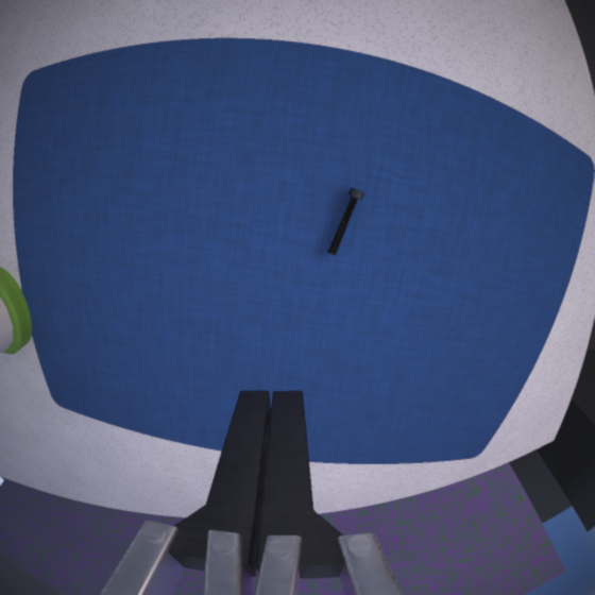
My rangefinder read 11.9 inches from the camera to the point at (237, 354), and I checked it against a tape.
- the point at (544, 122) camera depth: 8.1 inches
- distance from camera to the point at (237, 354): 11.9 inches
